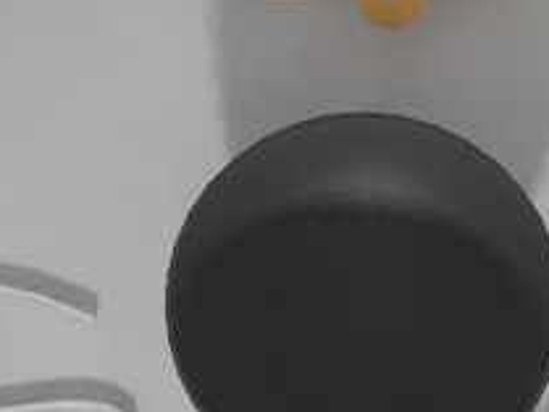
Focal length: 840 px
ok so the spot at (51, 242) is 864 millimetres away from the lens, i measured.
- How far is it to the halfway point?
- Going by the figure you gave, it's 432 millimetres.
